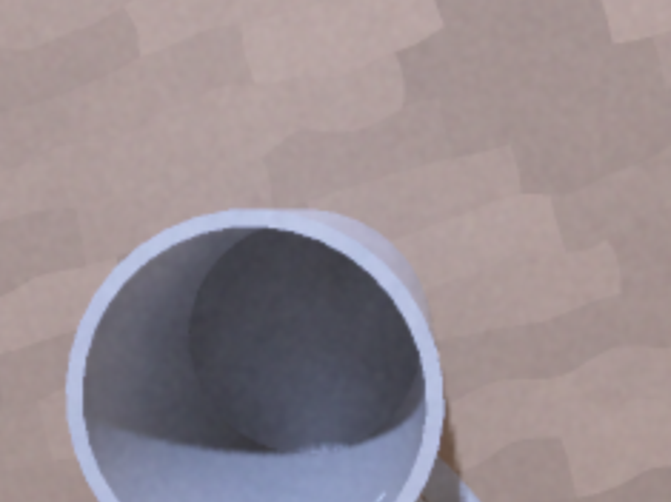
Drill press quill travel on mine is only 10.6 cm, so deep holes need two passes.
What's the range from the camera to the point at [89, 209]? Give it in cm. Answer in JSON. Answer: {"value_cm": 25.8}
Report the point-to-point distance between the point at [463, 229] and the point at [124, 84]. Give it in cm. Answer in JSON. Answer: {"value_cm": 9.9}
